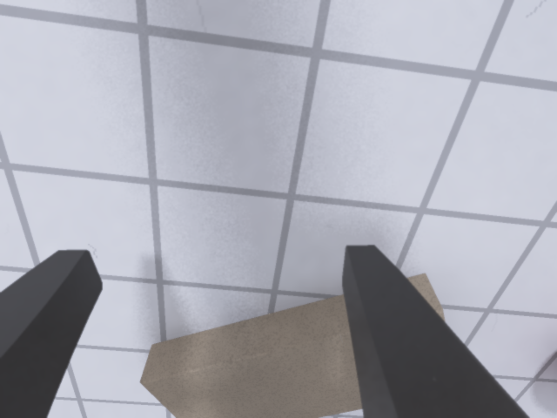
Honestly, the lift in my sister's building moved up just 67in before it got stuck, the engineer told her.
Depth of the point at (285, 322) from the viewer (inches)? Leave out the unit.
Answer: 6.6
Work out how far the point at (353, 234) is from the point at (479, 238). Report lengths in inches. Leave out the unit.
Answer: 2.1
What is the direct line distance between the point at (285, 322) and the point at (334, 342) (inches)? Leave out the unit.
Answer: 1
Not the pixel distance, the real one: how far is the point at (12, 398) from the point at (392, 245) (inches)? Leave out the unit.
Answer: 5.1
